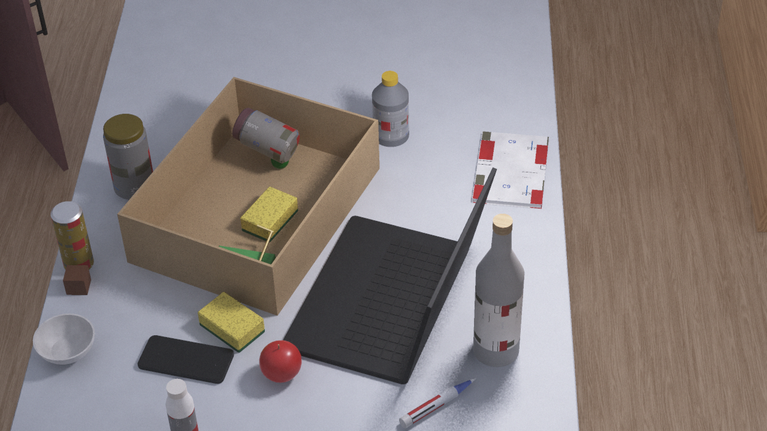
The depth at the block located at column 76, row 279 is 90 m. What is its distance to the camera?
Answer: Roughly 2.5 m. The 90 m figure must have the wrong number or unit.
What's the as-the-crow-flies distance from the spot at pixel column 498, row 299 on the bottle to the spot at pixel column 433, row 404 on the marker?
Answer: 0.2 m
